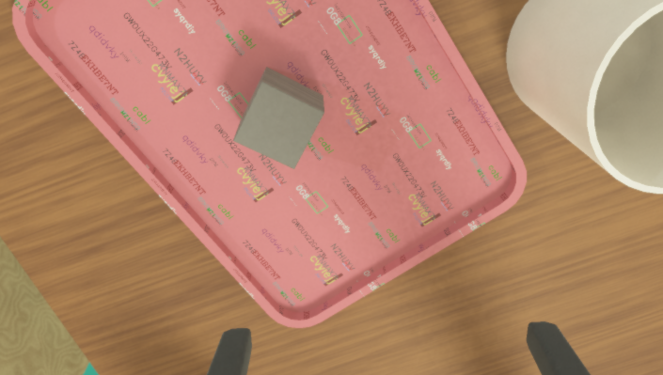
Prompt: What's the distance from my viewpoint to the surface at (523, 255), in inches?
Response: 16.2 in

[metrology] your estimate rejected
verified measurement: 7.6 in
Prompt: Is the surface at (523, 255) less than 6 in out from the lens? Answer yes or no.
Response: no

